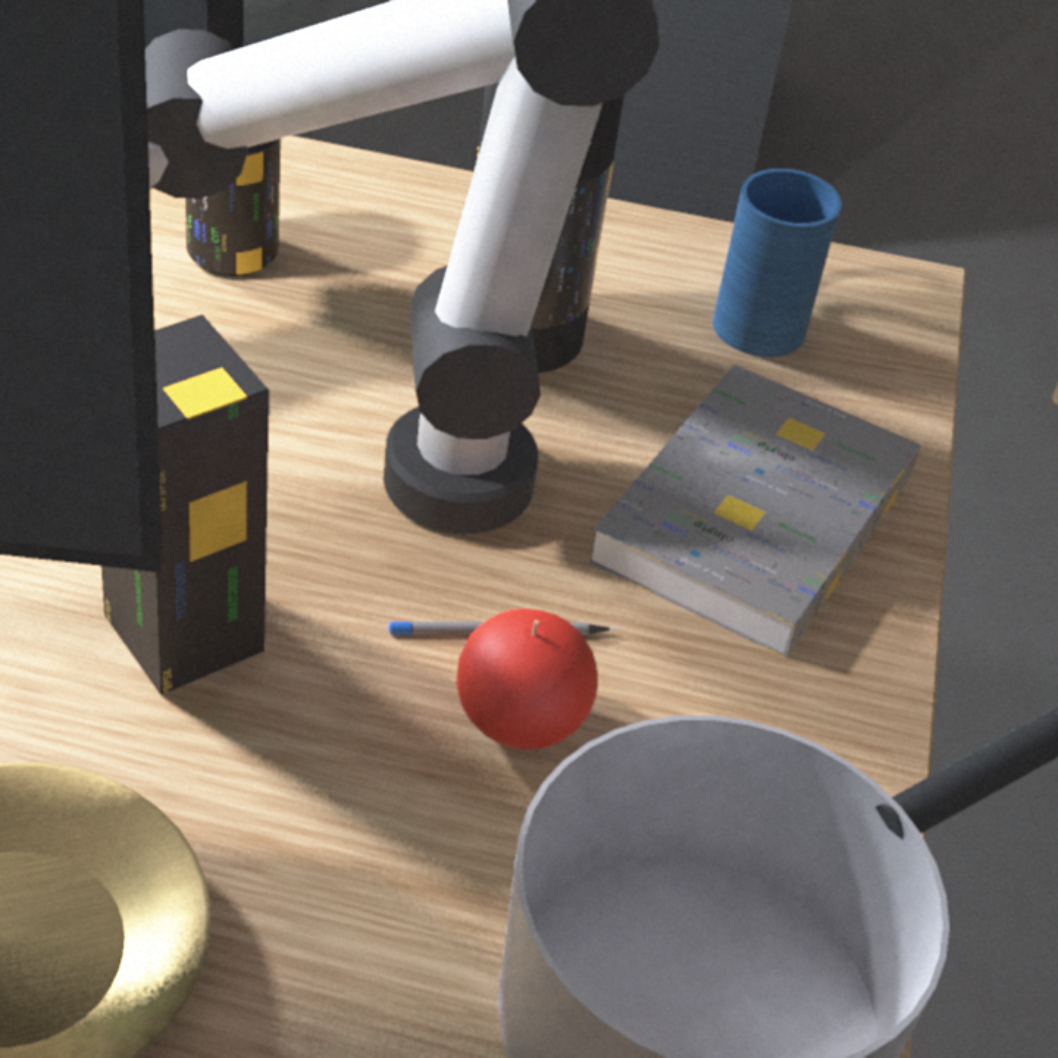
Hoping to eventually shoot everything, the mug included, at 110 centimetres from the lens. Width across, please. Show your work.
Distance from the camera ≈ 130.3 cm
Endpoints: (727, 251), (822, 274)
Size in pixels = √((822 - 727)² + (274 - 251)²) = 98 px
Focal length ≈ 1910 px
Real size = distance from the camera · size in pixels / focal length = 130.3 · 98 / 1910 = 6.7 cm
